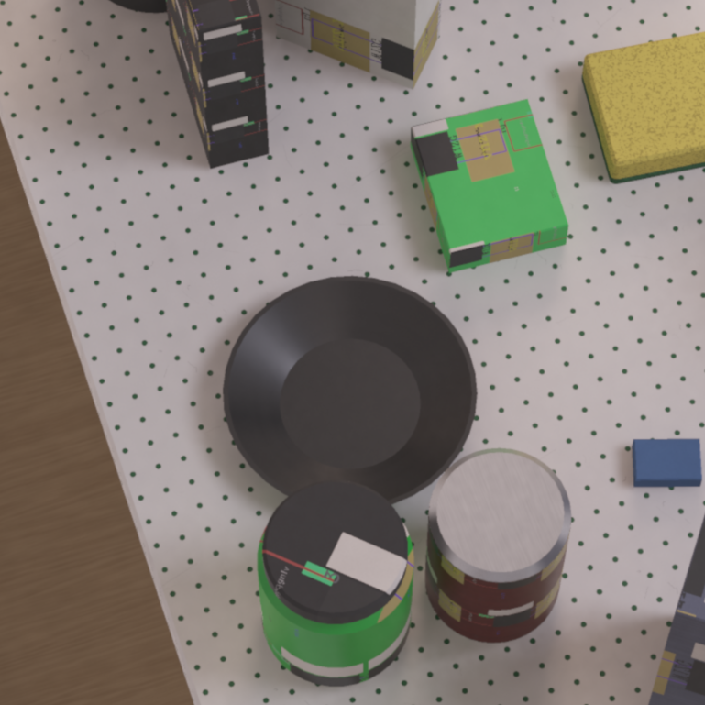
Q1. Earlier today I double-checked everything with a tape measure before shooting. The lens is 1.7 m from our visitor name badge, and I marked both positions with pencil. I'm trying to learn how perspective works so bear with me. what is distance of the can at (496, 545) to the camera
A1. 1.64 m

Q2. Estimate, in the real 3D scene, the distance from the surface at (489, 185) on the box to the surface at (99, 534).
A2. 0.69 m

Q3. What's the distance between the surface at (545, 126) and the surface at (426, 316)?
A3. 0.15 m

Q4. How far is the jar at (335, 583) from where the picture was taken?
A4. 1.63 m

